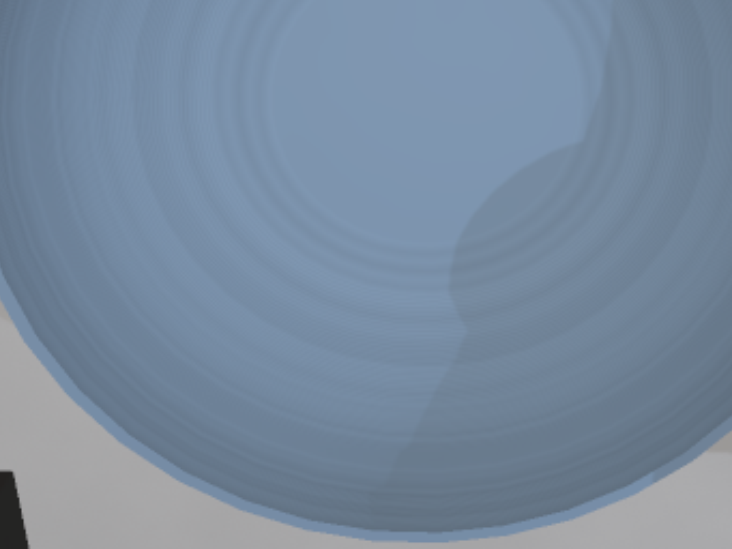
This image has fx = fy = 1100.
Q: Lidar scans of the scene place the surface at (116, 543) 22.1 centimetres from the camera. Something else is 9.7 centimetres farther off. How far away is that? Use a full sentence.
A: That comes to 31.8 centimetres.
